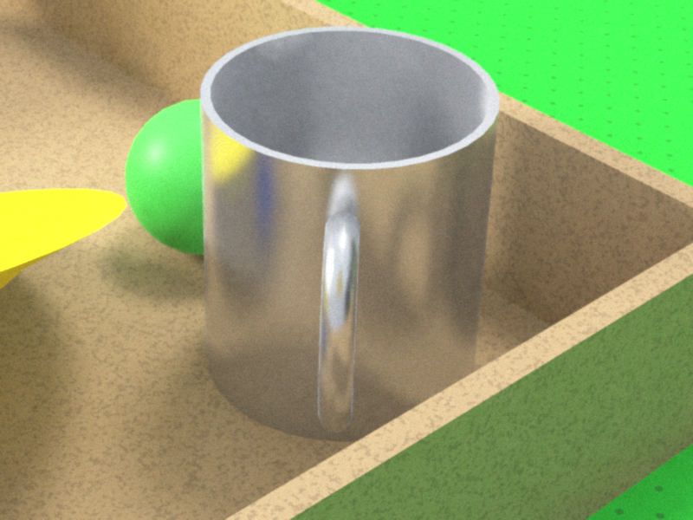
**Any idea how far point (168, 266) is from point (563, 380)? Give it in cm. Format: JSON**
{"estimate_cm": 19.6}

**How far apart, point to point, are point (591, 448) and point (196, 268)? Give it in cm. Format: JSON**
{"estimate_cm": 18}

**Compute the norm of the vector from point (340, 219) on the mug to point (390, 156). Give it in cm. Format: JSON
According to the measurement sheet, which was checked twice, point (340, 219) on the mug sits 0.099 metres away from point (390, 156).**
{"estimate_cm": 9.9}

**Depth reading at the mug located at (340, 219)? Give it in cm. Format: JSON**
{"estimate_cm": 45.2}

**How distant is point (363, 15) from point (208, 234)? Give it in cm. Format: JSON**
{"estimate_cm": 29.8}

